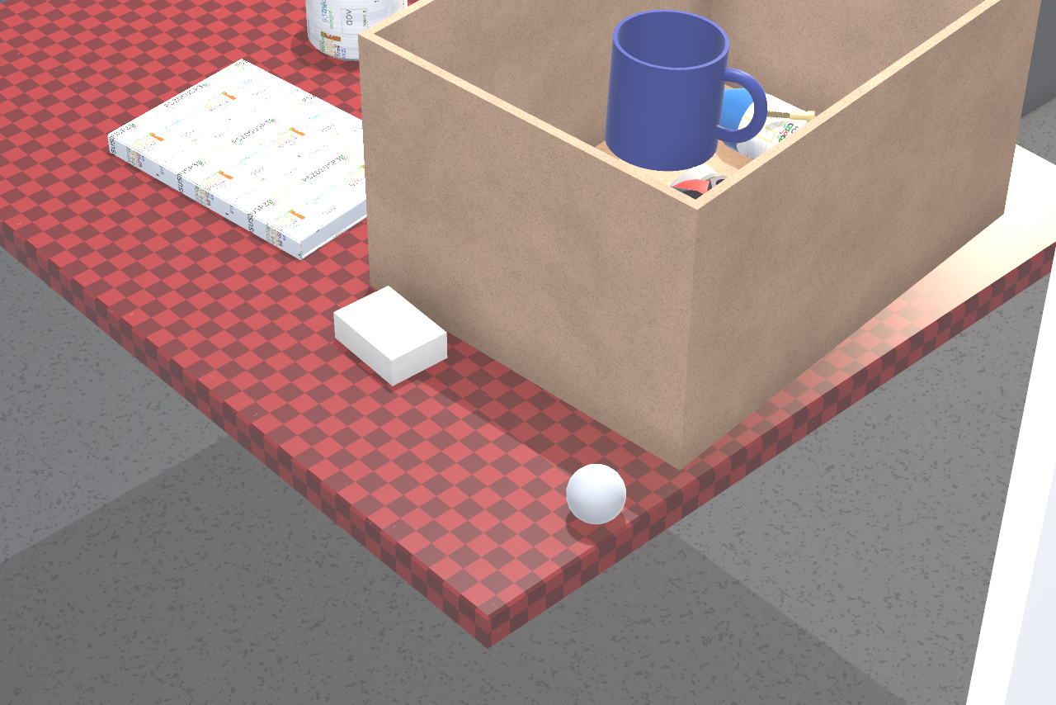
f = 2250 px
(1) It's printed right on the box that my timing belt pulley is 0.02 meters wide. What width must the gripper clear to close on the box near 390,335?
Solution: 0.07 meters.
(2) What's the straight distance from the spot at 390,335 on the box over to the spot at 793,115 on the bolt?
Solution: 0.38 meters.
